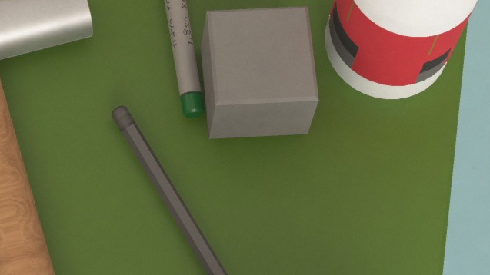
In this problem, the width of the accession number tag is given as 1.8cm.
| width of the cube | 4.6cm |
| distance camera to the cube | 70cm |
